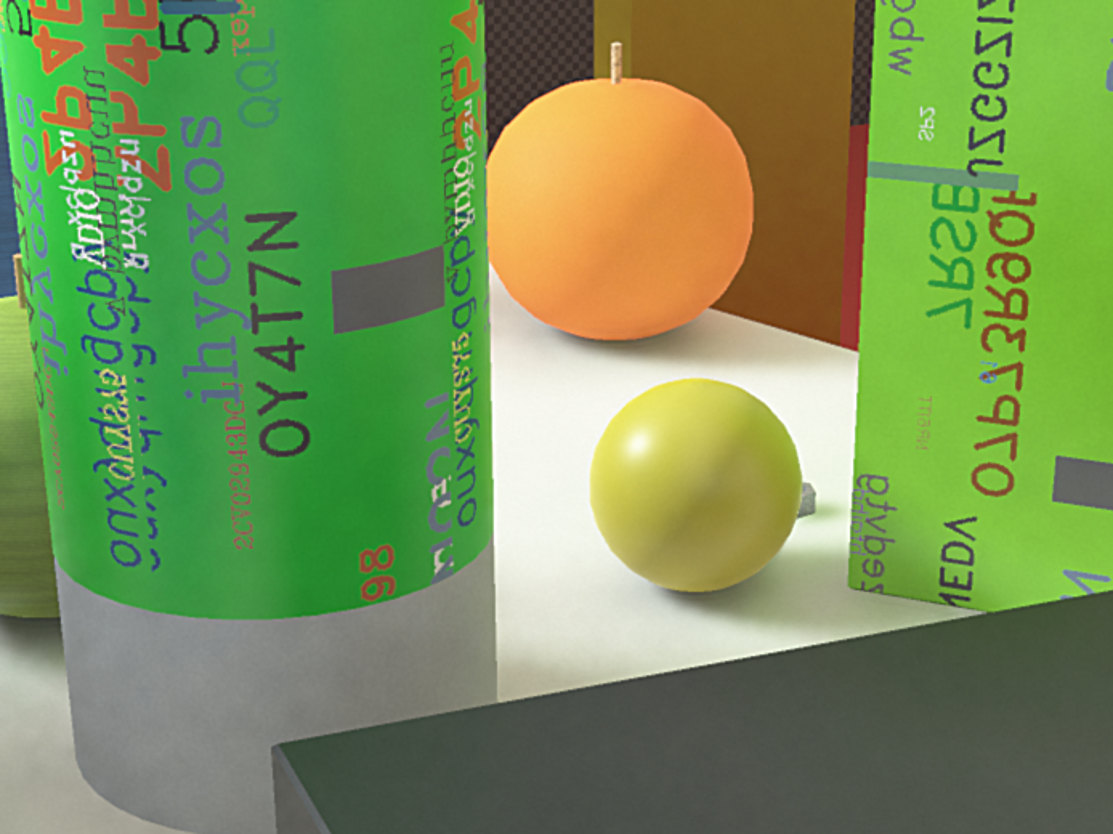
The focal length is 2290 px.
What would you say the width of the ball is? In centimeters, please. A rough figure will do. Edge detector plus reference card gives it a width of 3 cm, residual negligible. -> 3 cm
